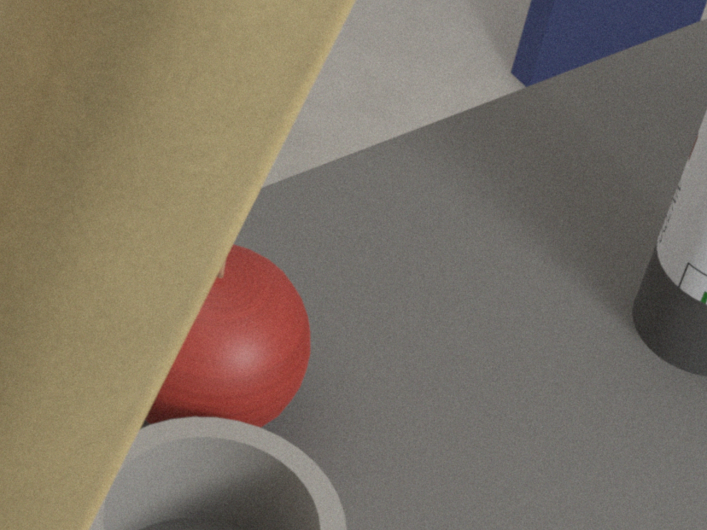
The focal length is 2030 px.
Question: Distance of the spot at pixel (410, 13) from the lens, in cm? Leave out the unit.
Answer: 237.5

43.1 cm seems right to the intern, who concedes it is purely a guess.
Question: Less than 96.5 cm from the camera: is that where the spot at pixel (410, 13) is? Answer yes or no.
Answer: no

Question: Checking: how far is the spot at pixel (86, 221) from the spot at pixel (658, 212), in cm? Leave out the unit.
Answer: 59.3

